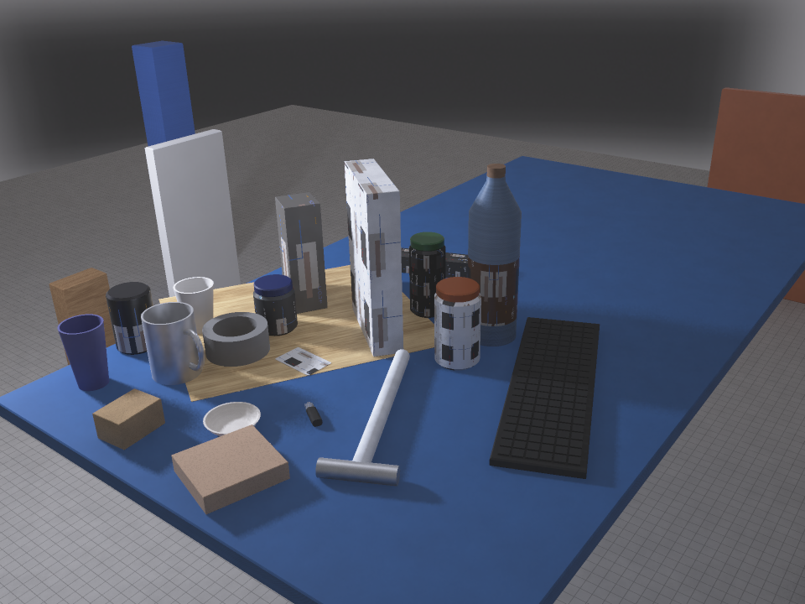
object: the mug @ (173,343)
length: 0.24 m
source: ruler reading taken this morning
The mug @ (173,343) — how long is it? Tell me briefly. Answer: 0.24 m.
